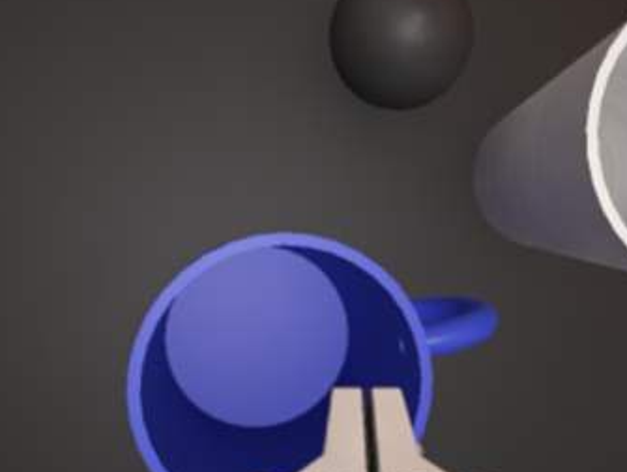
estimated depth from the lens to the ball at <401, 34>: 22 cm
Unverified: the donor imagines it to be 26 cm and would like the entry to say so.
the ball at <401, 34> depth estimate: 22 cm
